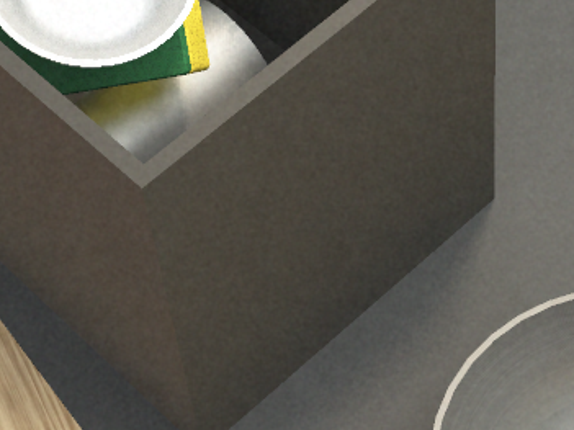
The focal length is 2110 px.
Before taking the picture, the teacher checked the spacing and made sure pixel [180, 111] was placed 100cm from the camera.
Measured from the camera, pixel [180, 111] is 100cm away.
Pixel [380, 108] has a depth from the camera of 89.2cm.
